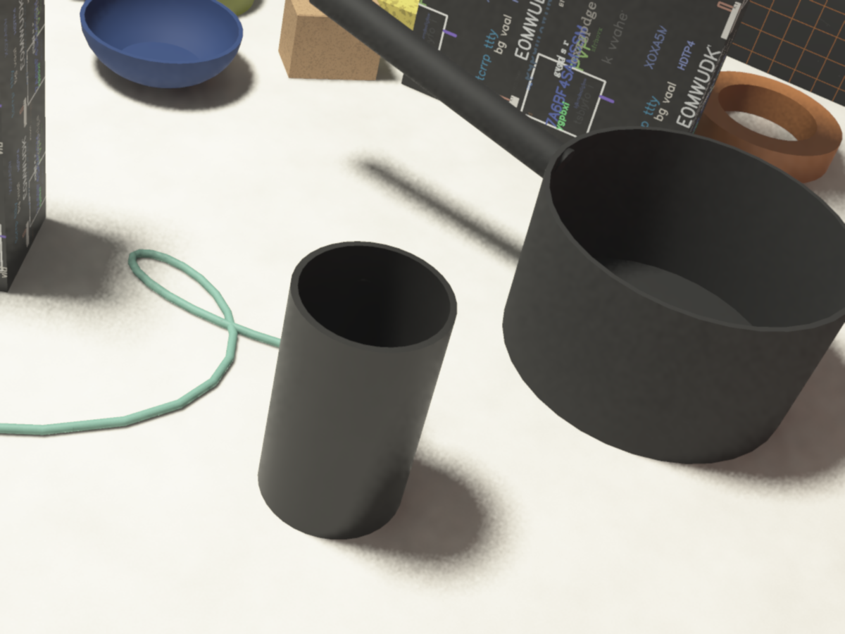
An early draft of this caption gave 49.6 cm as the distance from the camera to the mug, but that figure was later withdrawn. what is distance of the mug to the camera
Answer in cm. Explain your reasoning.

Real span ≈ 6.5 cm
Endpoints: (275, 368), (426, 413)
Span in pixels = √((426 - 275)² + (413 - 368)²) = 158 px
Focal length ≈ 1160 px
Depth = focal length × real span / span in pixels = 1160 × 6.5 / 158 = 47.7 cm
